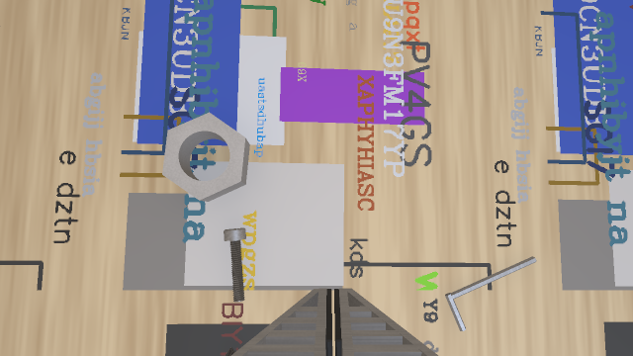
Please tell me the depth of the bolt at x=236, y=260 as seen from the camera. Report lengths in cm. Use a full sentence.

In camera coordinates, the bolt at x=236, y=260 has a depth of 16.4 cm.

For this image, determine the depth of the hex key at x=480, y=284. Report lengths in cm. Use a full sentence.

Seen from the camera, the hex key at x=480, y=284 lies at a depth of 17.3 cm.

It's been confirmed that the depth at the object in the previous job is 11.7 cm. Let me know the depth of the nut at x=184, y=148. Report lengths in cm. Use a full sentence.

Relative to the camera, the nut at x=184, y=148 sits at a depth of 16.1 cm.

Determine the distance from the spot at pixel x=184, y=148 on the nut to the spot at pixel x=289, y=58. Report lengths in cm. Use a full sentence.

Going straight from the spot at pixel x=184, y=148 on the nut to the spot at pixel x=289, y=58 covers 6.5 cm.

